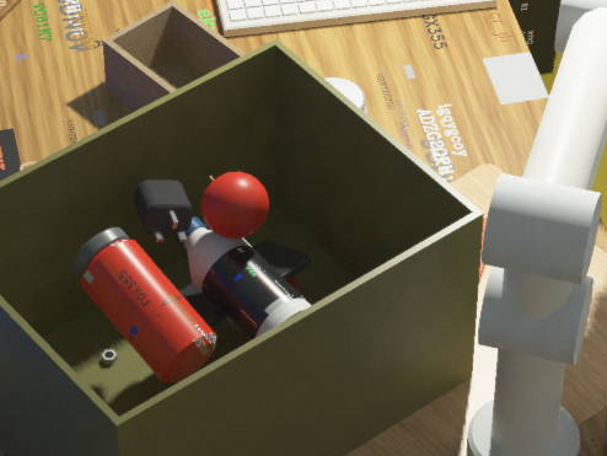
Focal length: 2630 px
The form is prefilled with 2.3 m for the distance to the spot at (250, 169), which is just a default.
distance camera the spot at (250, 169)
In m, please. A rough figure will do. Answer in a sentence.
I'd say 2.6 m.

